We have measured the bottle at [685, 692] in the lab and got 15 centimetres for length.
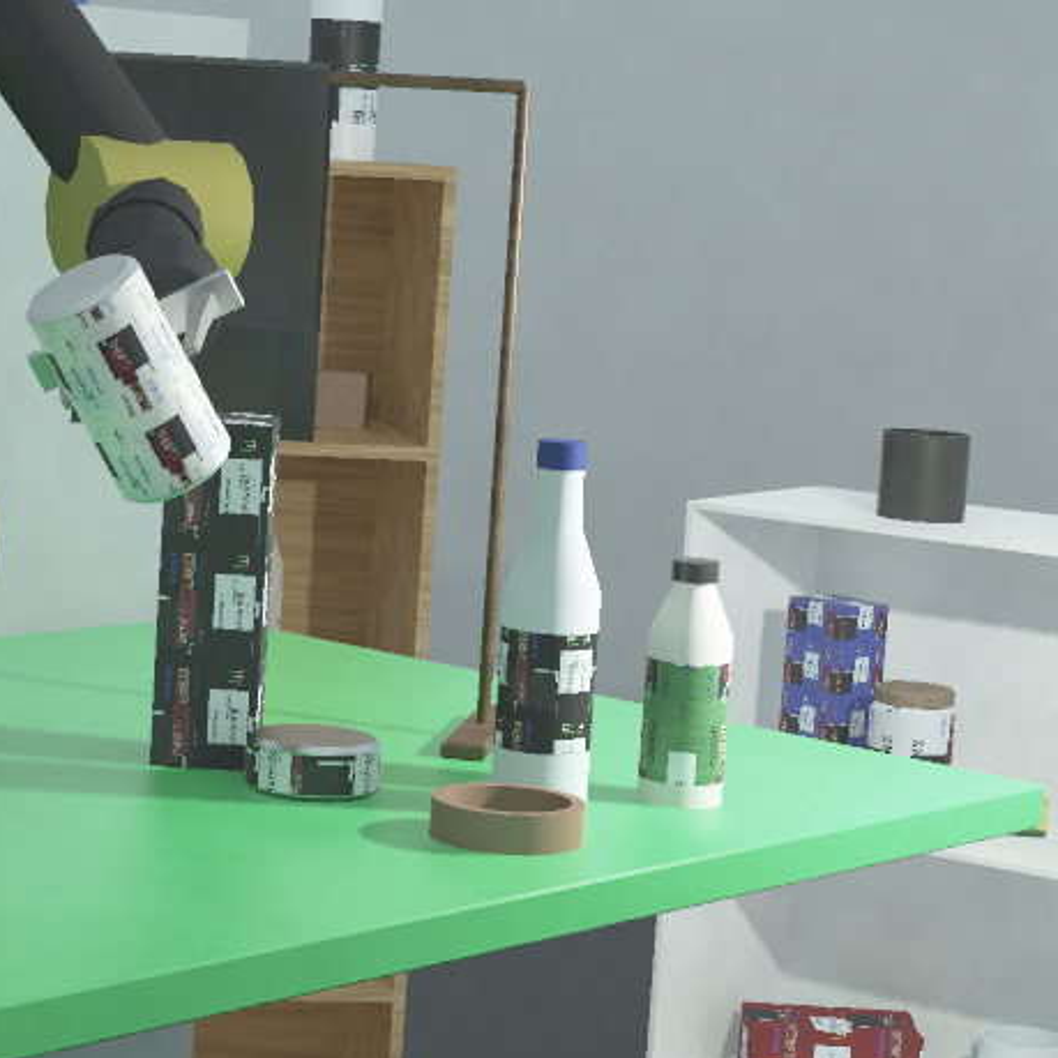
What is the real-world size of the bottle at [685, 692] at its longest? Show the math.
Physical size ~ 15.0 cm (given)
No estimate is needed, so the answer is 15.0 cm.
